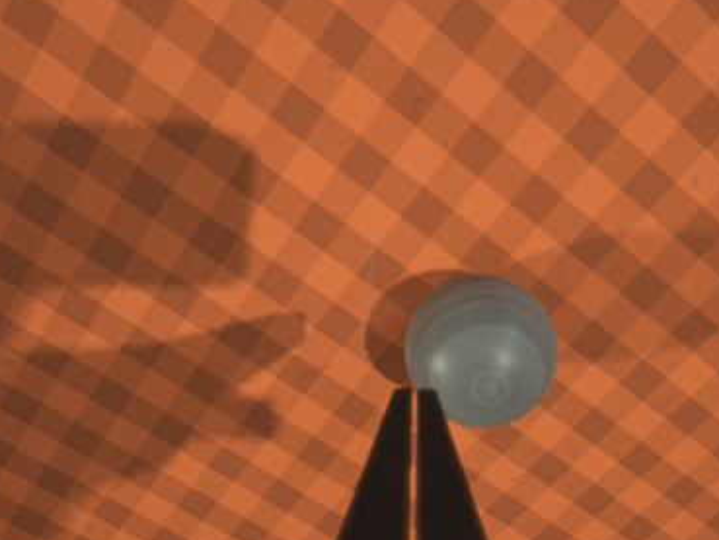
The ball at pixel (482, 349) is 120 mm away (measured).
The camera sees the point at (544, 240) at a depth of 151 mm.
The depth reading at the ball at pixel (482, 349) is 120 mm.
